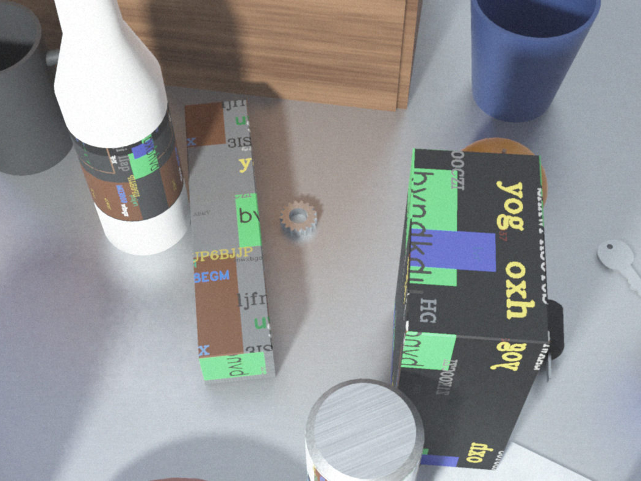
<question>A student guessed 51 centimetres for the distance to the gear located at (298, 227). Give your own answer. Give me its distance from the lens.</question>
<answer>Looks like 64.1 centimetres.</answer>
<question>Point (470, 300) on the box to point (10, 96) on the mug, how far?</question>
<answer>It comes to 33.8 centimetres.</answer>
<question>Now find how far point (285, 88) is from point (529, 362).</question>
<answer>roughly 33.2 centimetres</answer>
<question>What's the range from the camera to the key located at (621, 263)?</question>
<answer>It's about 63 centimetres away.</answer>
